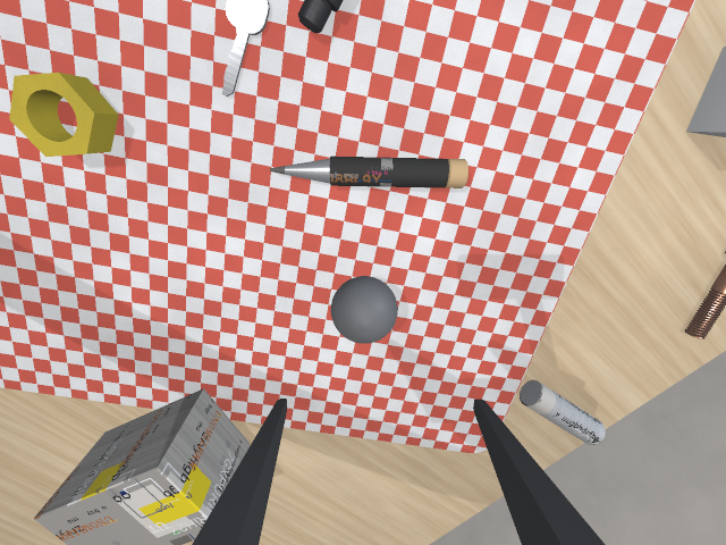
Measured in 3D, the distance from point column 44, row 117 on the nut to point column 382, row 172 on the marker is 0.186 meters.
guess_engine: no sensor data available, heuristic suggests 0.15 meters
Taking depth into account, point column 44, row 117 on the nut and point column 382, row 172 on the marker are 0.186 meters apart.
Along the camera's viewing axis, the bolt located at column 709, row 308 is 0.242 meters out.
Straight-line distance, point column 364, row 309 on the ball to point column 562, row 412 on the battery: 0.178 meters.
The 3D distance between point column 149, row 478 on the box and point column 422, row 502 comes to 0.235 meters.
